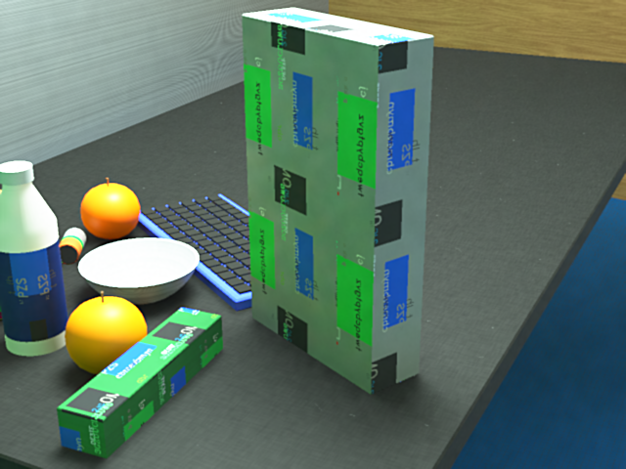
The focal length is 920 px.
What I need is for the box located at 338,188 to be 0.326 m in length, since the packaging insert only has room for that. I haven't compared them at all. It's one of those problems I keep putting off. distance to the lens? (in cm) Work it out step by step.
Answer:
Real size ≈ 31.4 cm
Edges: (322, 362), (338, 17)
Size in pixels = √((338 - 322)² + (362 - 17)²) = 345 px
Distance from the camera = focal length × real size / size in pixels = 920 × 31.4 / 345 = 83.7 cm
